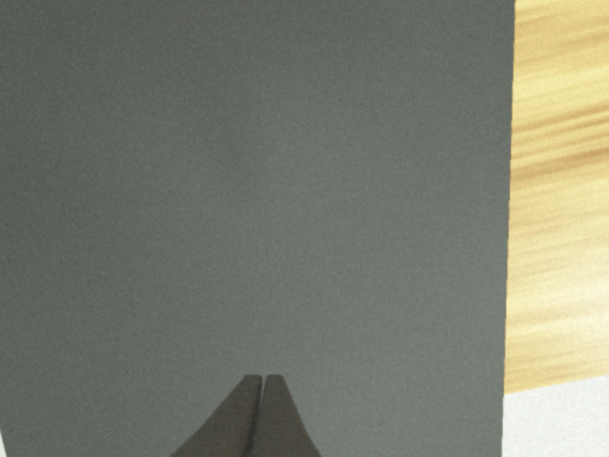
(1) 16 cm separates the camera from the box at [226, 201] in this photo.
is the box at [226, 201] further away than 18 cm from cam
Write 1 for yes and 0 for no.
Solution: 0
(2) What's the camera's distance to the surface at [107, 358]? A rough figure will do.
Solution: 17 cm
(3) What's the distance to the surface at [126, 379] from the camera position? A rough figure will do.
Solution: 17 cm
